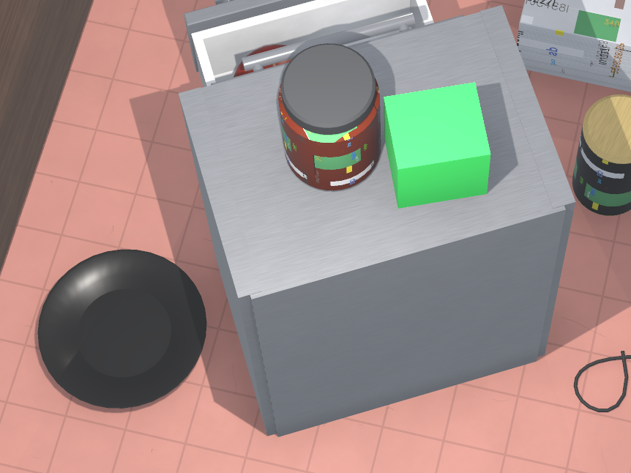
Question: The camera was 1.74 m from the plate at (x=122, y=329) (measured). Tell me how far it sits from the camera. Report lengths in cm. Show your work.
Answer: Distance from the camera ≈ 174.0 cm, as given
No estimate is needed, so the answer is 174.0 cm.
